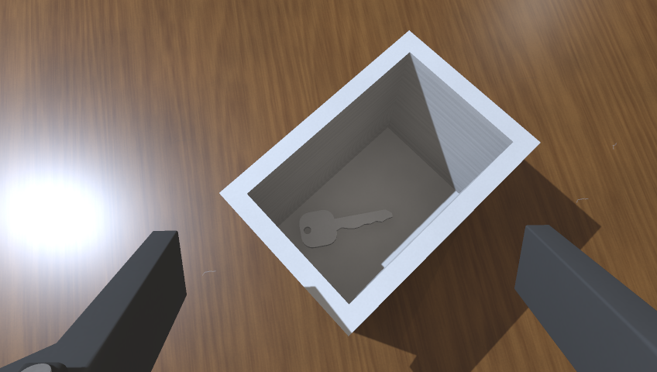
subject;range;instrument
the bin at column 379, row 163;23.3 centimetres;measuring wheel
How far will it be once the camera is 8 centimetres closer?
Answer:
15.3 centimetres
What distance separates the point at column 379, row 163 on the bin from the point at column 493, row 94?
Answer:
7.9 centimetres
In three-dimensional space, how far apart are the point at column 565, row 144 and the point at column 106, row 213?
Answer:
25.1 centimetres
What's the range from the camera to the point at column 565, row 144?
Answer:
23.8 centimetres
